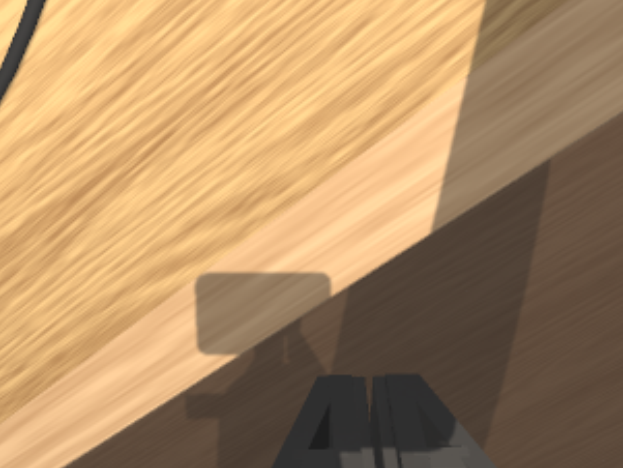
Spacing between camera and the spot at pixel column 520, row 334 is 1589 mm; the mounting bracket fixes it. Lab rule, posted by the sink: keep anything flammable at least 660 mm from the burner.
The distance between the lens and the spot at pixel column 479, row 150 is 383 mm.
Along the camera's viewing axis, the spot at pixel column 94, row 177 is 383 mm out.
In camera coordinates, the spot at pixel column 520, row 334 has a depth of 1589 mm.
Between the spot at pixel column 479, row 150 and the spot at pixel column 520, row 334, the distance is 1262 mm.
